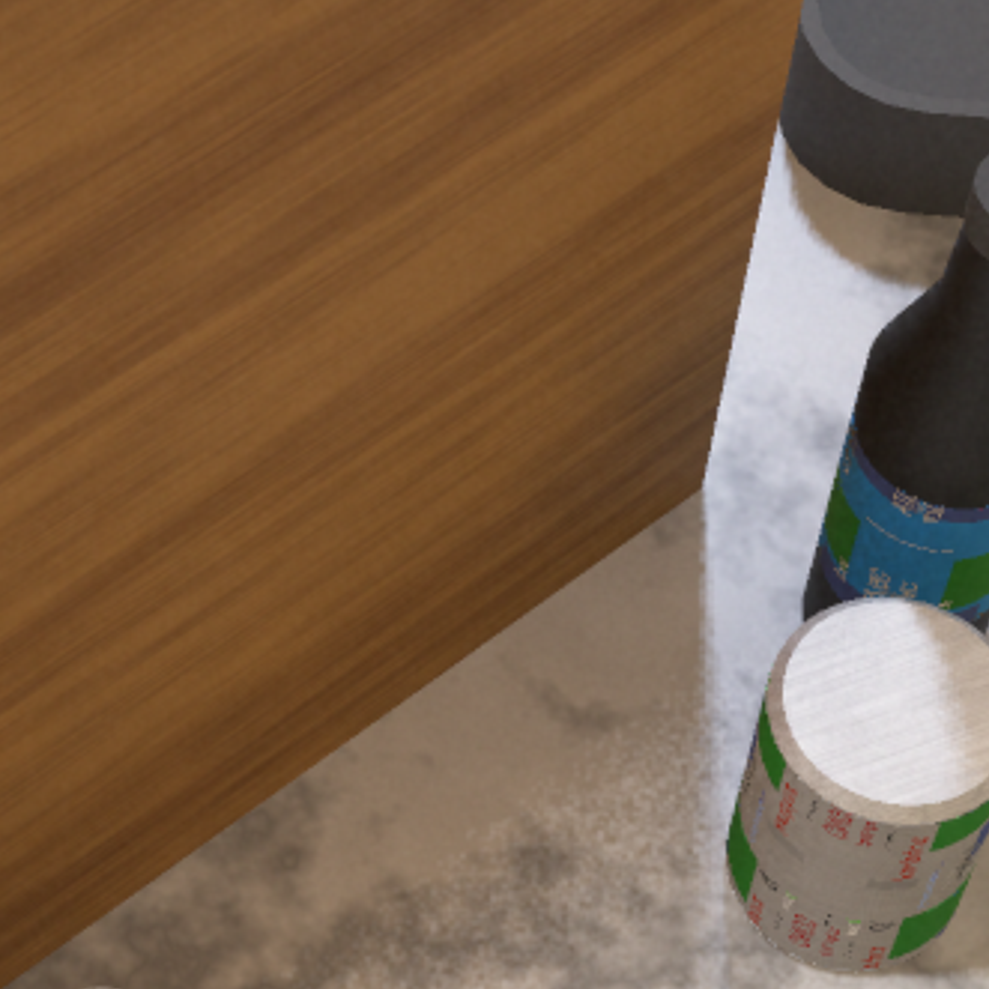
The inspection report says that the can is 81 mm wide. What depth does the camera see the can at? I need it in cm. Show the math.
Actual span ≈ 8.1 cm (from the question)
Opposite edges: (754, 737), (987, 830)
Apparent span = sqrt((987 - 754)^2 + (830 - 737)^2) = 251 px
Focal length ≈ 3180 px
Depth = focal length * actual span / apparent span = 3180 * 8.1 / 251 = 102.6 cm
